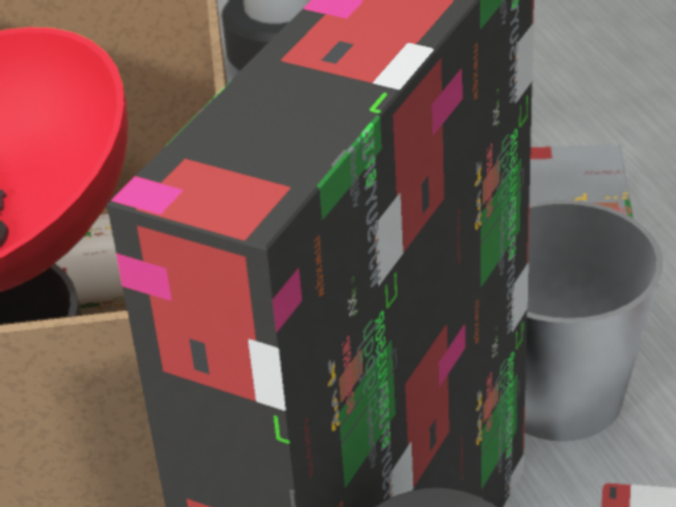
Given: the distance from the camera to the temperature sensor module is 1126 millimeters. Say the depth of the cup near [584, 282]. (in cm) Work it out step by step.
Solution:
True size ≈ 11.1 cm
Endpoints: (591, 434), (596, 203)
Apparent size = √((596 − 591)² + (434 − 203)²) = 231 px
Focal length ≈ 1610 px
Depth = focal length × true size ÷ apparent size = 1610 × 11.1 ÷ 231 = 77.4 cm
